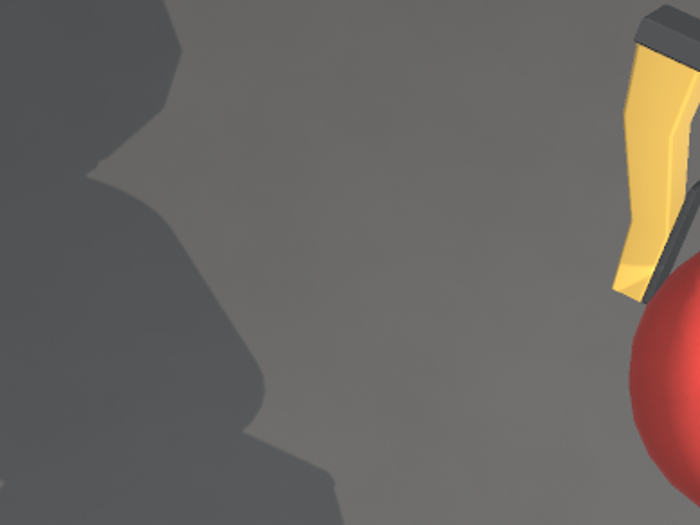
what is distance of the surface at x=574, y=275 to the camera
around 0.837 m
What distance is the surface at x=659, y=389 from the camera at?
around 0.59 m
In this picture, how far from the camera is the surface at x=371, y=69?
around 0.889 m
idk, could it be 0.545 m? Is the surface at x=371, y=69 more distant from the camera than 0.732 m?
yep
